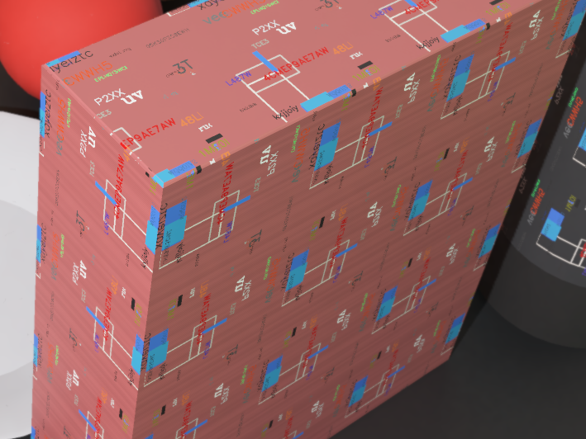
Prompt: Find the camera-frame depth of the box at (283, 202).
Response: 403 millimeters

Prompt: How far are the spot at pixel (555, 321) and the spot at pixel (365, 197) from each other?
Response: 198 millimeters

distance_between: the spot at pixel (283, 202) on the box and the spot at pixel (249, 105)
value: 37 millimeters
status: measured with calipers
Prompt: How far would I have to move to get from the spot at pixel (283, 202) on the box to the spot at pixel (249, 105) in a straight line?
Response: 37 millimeters

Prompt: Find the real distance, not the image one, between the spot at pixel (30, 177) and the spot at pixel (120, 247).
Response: 244 millimeters

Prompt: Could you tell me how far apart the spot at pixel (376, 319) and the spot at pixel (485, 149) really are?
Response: 78 millimeters

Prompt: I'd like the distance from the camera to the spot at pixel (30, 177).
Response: 616 millimeters

